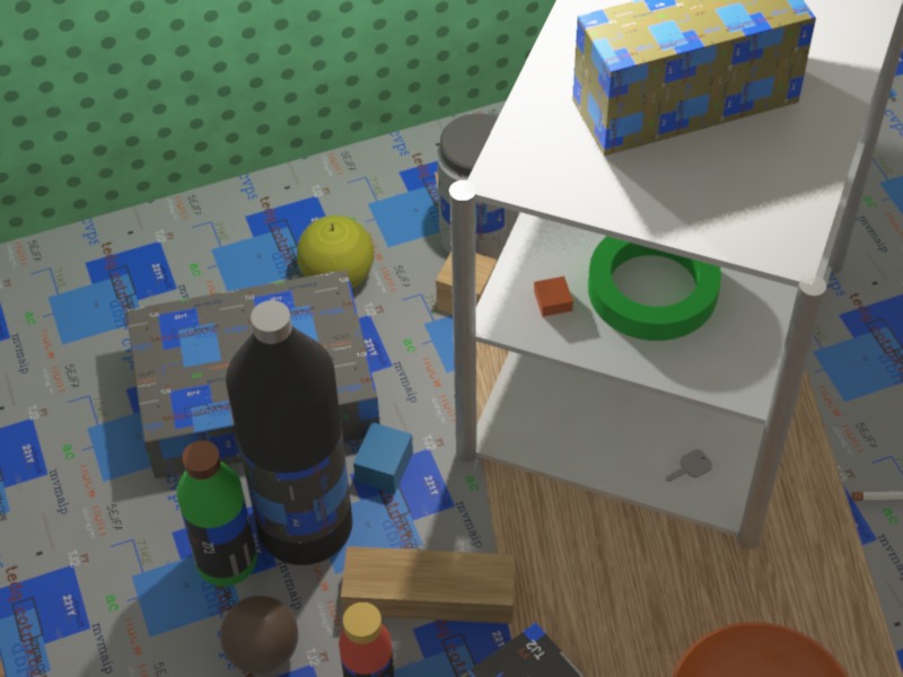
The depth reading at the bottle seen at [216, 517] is 1.4 m.
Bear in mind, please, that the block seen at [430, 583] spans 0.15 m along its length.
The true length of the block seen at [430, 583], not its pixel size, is 0.15 m.
